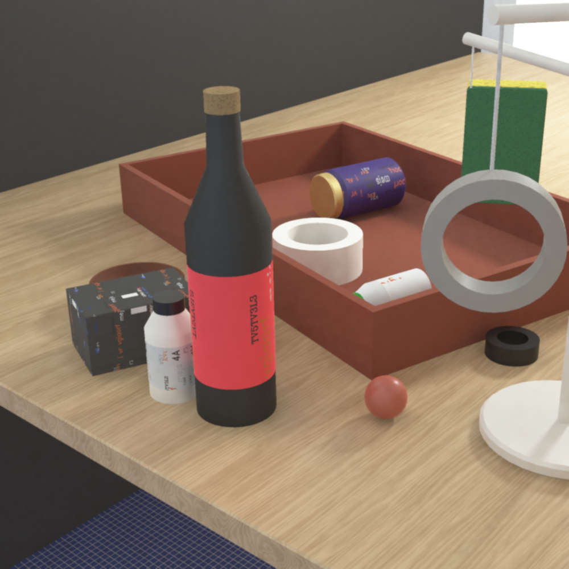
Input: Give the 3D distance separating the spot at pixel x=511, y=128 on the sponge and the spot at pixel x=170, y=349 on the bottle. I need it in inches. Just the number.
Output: 14.4
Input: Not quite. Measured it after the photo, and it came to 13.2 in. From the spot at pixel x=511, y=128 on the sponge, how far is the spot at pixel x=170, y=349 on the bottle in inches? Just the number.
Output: 13.2
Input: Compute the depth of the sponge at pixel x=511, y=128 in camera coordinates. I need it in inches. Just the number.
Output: 29.7
